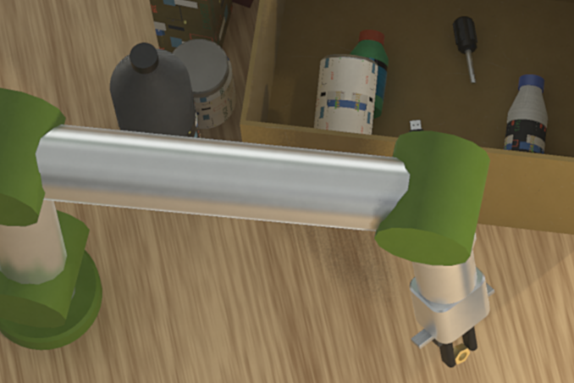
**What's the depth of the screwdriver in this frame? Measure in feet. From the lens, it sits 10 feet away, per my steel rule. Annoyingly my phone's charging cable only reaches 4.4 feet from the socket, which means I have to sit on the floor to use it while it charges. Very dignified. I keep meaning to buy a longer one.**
10 feet

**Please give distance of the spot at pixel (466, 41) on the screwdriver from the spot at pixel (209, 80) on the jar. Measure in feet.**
~1 foot

